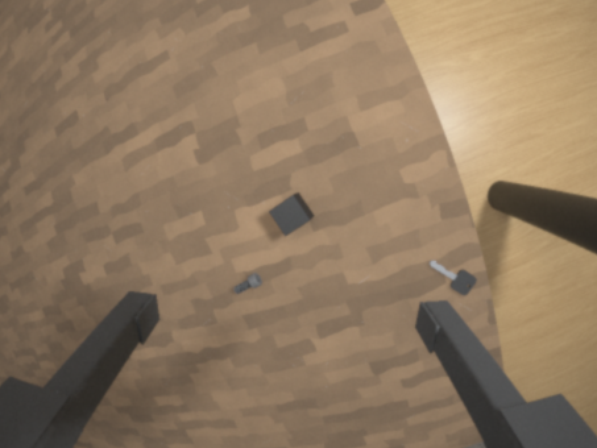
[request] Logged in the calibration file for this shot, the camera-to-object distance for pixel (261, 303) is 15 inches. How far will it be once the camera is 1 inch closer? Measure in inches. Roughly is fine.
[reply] 14 inches
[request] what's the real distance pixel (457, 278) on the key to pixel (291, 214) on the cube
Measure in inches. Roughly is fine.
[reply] 7 inches
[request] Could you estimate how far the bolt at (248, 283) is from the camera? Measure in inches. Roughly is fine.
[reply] 14 inches
